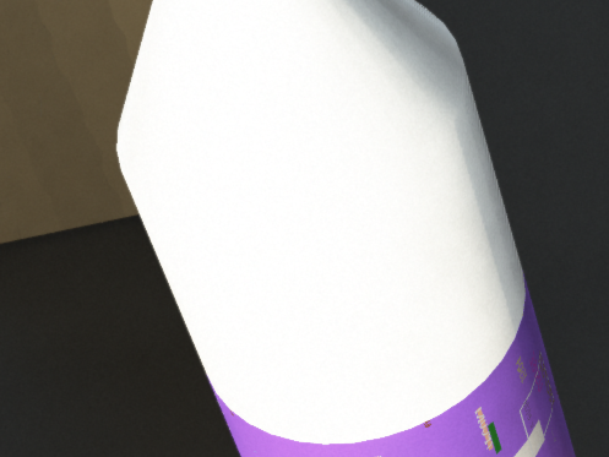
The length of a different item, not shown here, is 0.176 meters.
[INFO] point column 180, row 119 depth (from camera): 0.623 meters
